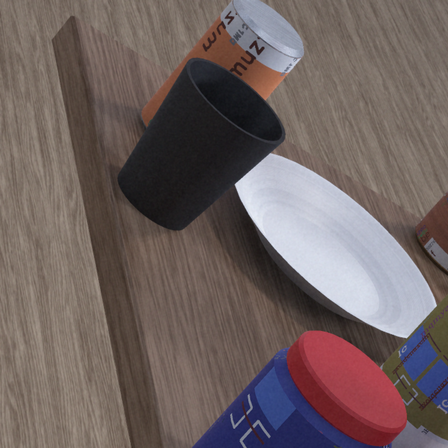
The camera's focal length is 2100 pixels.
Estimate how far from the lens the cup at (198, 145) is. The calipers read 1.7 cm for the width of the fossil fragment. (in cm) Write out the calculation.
Real size ~ 7.3 cm
Edges: (157, 111), (232, 186)
Size in pixels = sqrt((232 - 157)**2 + (186 - 111)**2) = 106 px
Depth = focal length * real size / size in pixels = 2100 * 7.3 / 106 = 144.6 cm
